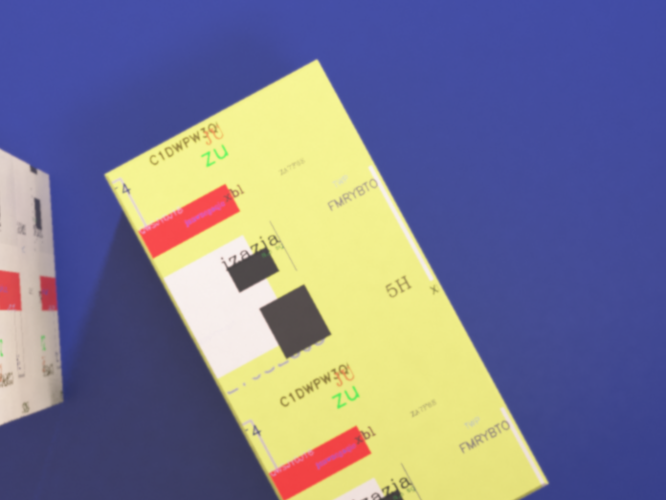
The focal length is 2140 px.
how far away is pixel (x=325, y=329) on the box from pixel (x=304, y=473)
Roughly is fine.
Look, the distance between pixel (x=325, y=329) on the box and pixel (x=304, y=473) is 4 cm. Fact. 4 cm
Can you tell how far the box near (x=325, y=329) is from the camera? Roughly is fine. 59 cm
